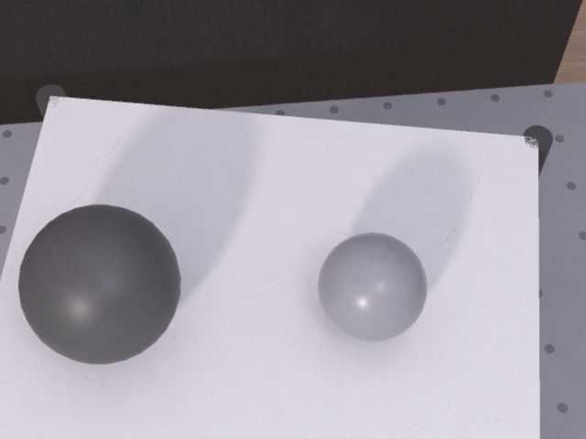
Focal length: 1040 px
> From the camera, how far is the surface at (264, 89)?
The camera is 103.3 centimetres from the surface at (264, 89).
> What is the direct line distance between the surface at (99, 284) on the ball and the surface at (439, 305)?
About 13.2 centimetres.
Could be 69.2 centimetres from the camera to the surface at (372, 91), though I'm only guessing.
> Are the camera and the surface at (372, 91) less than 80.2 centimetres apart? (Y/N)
N
